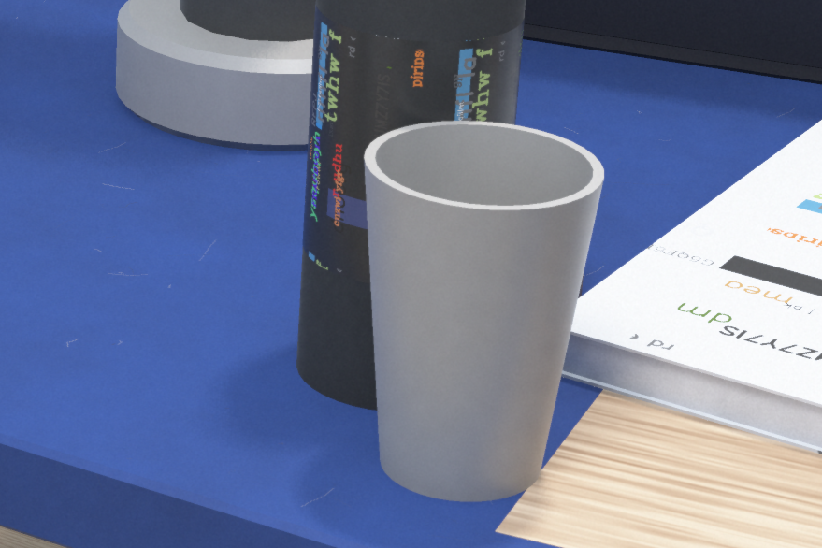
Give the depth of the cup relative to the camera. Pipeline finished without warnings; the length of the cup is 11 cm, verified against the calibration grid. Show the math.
Physical span ≈ 11.0 cm (given)
Edges: (481, 122), (501, 497)
Span in the image = √((501 - 481)² + (497 - 122)²) = 376 px
Focal length ≈ 2770 px
Depth = focal length × physical span / span in the image = 2770 × 11.0 / 376 = 81.0 cm
